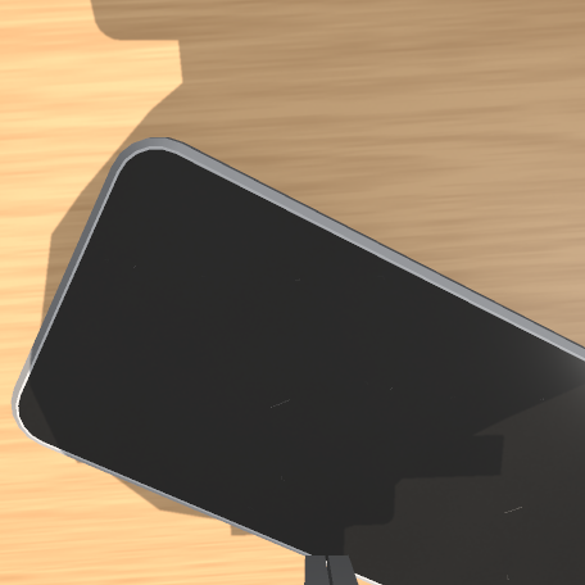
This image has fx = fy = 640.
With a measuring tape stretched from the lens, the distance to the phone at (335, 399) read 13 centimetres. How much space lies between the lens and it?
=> 13 centimetres
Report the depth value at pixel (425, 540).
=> 14 centimetres
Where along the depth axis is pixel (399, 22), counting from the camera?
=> 12 centimetres
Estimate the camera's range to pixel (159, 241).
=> 11.9 centimetres
